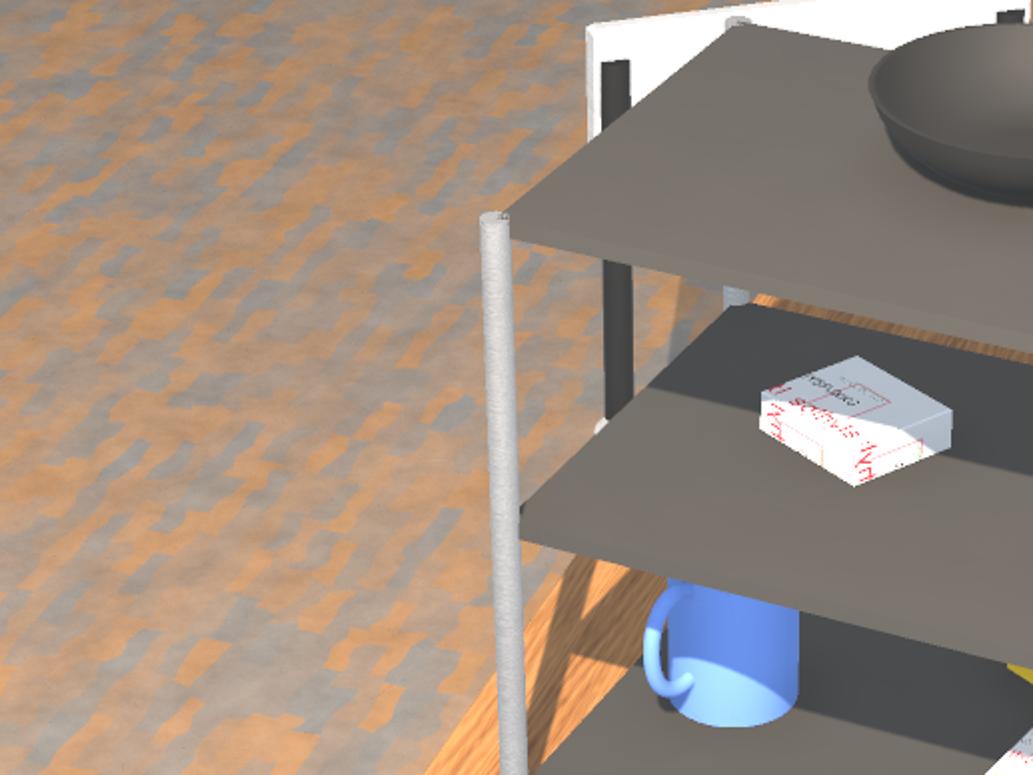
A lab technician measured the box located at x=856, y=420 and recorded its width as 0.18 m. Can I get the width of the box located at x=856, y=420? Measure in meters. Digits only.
0.18
